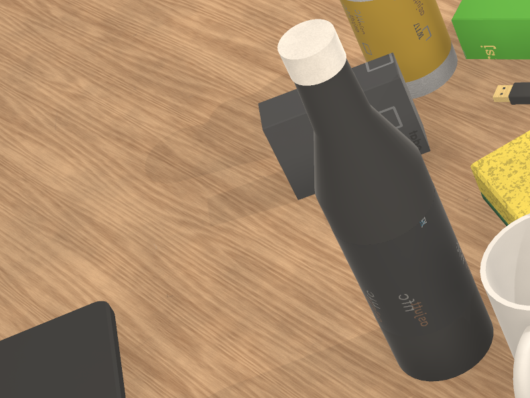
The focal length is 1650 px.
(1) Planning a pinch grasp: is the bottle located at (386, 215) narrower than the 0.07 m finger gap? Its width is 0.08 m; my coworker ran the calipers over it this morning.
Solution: nope
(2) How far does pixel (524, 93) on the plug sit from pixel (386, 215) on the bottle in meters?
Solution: approximately 0.36 m
